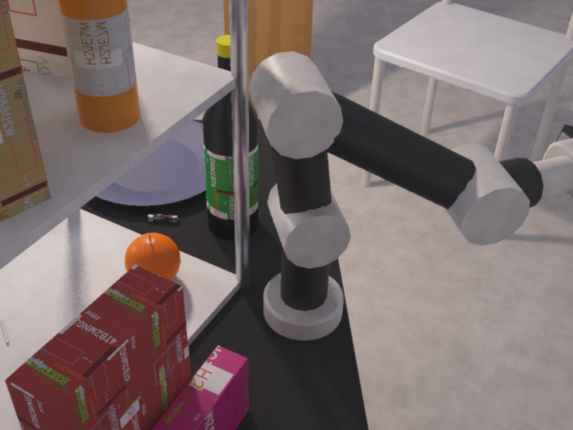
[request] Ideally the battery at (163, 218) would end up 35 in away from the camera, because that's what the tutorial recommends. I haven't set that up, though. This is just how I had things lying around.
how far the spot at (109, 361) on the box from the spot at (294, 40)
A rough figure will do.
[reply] 74 in
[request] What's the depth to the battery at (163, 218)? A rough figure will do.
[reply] 43 in
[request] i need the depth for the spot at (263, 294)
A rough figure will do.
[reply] 39 in
